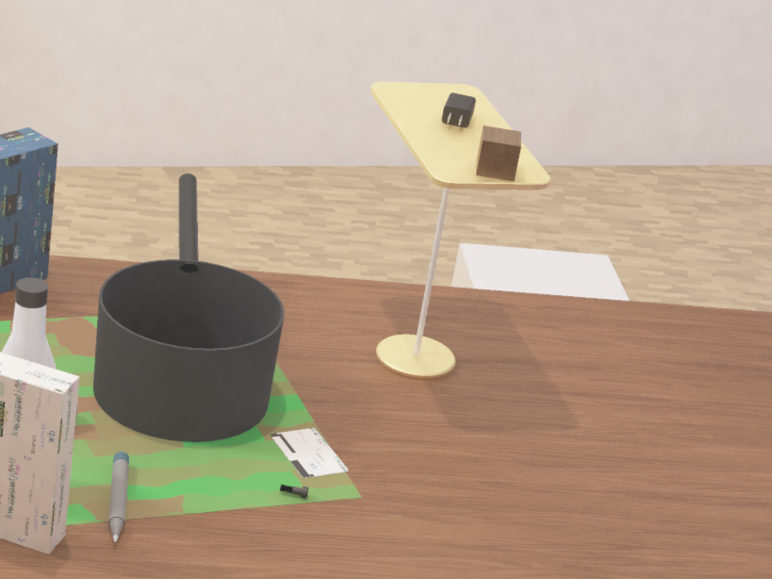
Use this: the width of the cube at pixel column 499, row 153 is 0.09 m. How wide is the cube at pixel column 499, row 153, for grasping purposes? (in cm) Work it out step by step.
True size = 9.0 cm (given)
No estimate is needed, so the answer is 9.0 cm.
